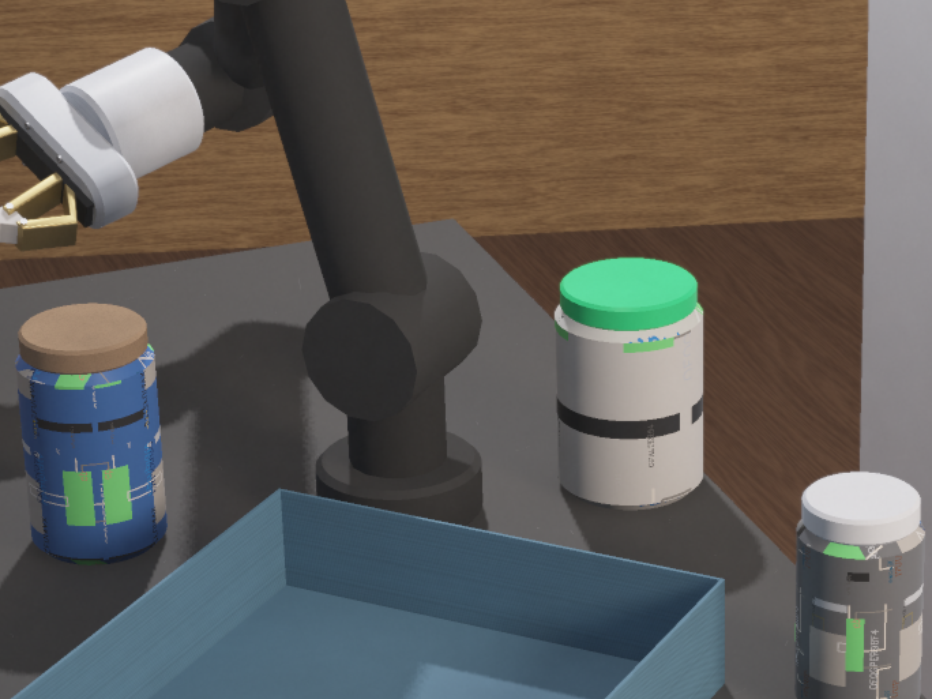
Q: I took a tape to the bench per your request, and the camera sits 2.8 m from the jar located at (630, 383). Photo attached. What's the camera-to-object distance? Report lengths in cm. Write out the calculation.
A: Depth ~ 280.0 cm (given)
No estimate is needed, so the answer is 280.0 cm.
